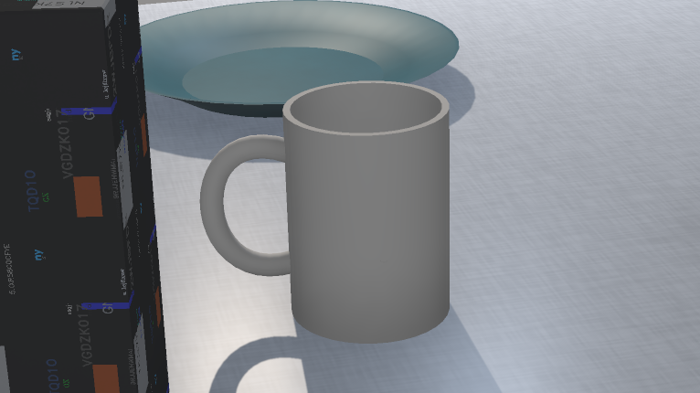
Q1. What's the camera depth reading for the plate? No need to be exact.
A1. It's 98 cm away.

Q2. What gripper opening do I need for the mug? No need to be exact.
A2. About 10 cm.

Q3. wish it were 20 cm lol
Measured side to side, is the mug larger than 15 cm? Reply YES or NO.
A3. NO.

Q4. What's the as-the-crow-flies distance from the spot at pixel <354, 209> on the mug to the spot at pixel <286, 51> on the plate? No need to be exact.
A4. About 41 cm.

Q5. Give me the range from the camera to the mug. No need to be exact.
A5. The mug sits about 59 cm away.

